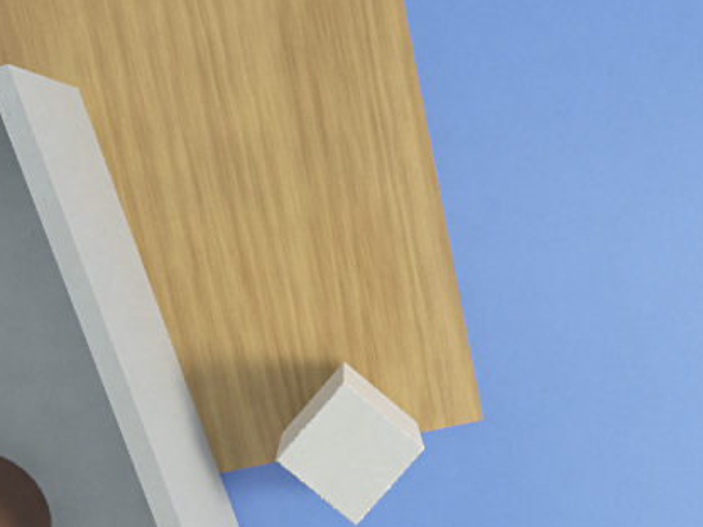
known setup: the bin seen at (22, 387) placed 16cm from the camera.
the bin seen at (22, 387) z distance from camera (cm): 16
